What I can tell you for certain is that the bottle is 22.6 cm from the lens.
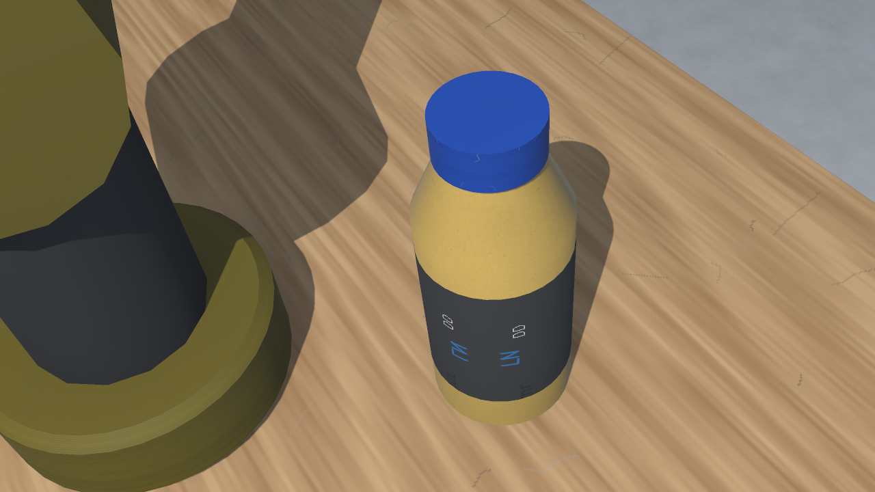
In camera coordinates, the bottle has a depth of 22.6 cm.
